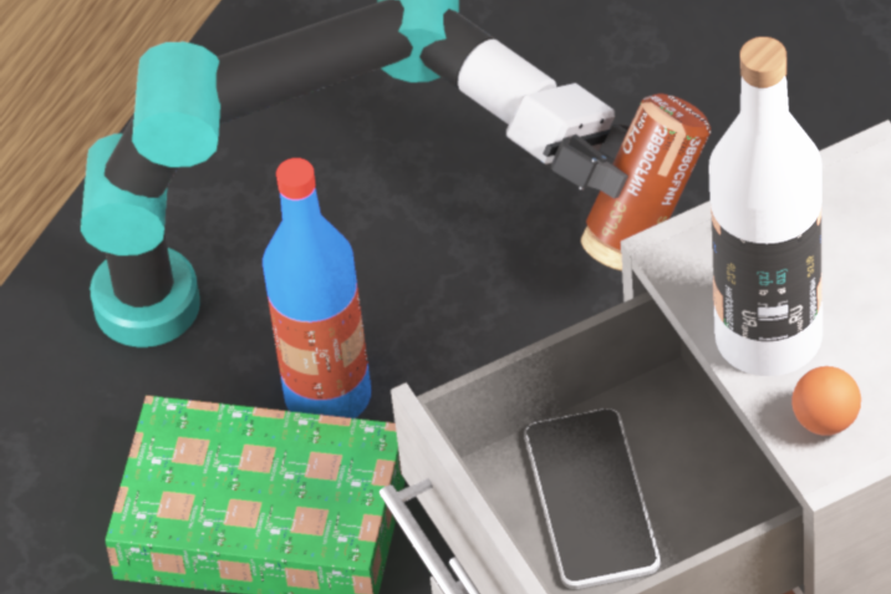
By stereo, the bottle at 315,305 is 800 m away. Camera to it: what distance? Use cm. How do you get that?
800 m can't be right, so I'll go by the picture.
Real span ≈ 7.5 cm
Edges: (267, 296), (356, 283)
Apparent span = sqrt((356 - 267)^2 + (296 - 283)^2) = 90 px
Focal length ≈ 4610 px
Depth = focal length * real span / apparent span = 4610 * 7.5 / 90 = 384.2 cm
